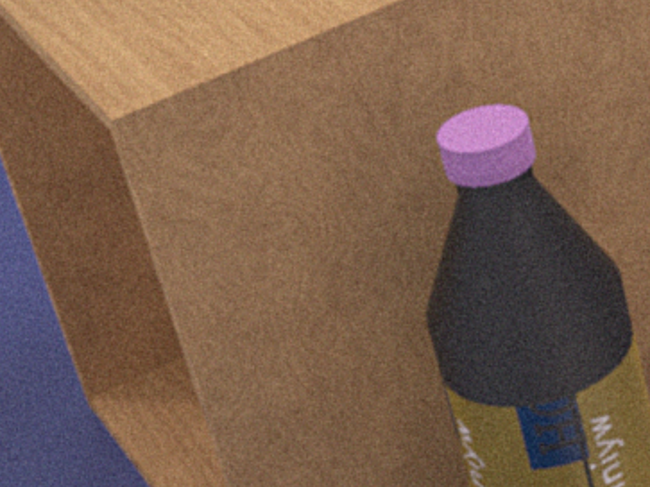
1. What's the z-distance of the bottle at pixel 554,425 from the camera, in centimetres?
The camera is 82.5 cm from the bottle at pixel 554,425.
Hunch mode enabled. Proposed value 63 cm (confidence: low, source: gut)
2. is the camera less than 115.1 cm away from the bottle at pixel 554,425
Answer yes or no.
yes
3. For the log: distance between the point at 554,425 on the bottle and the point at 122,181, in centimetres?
~32.6 cm
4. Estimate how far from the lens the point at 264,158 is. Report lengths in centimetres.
84.1 cm.
